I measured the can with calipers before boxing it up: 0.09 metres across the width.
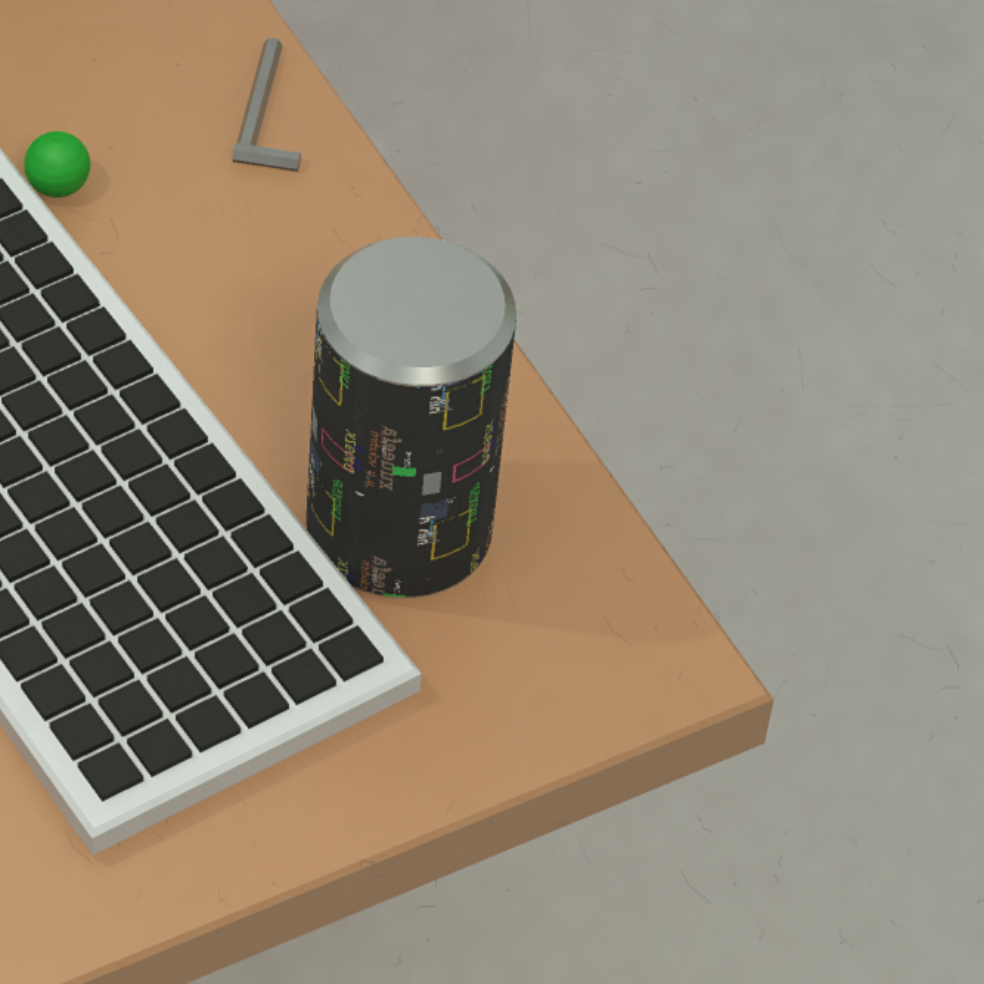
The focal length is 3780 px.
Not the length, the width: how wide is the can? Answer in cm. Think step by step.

Physical span ≈ 9.0 cm, as given
So the width is 9.0 cm.
